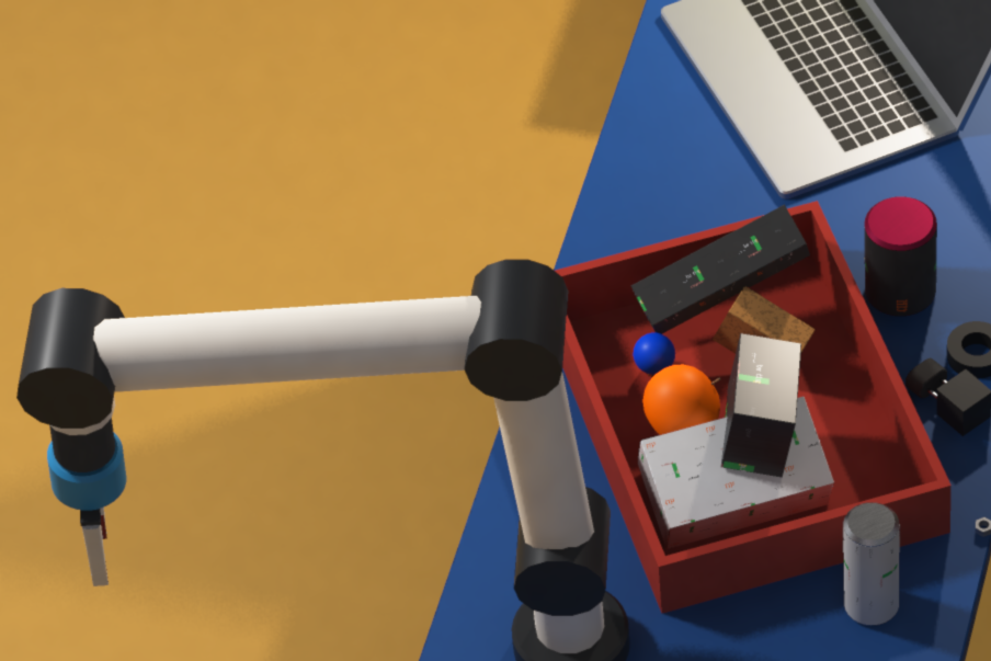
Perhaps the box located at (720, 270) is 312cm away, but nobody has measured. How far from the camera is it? 431cm
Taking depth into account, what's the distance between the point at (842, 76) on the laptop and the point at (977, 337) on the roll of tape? 40cm
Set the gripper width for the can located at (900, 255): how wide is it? 7cm
